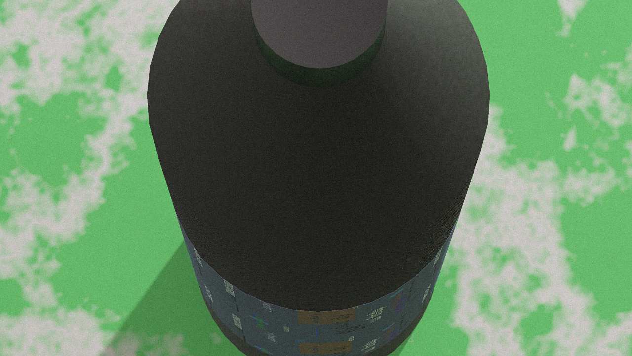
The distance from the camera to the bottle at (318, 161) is 49.5 centimeters.
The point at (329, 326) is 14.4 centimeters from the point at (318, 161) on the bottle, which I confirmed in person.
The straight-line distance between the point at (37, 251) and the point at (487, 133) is 17.2 centimeters.
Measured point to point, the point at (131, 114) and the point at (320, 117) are 29.9 centimeters apart.
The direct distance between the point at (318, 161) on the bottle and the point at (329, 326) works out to 14.4 centimeters.
